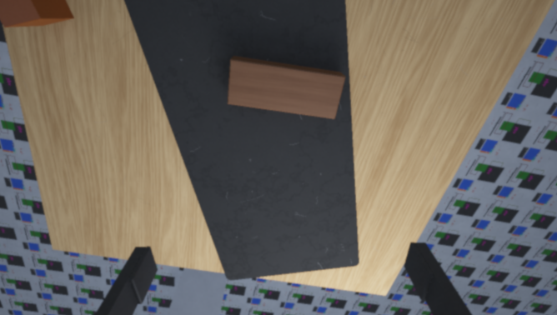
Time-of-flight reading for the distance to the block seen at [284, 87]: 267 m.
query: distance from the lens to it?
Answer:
267 m can't be right. It looks like about 267 mm.
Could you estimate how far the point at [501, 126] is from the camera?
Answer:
1299 mm
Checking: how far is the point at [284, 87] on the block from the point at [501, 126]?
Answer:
1497 mm
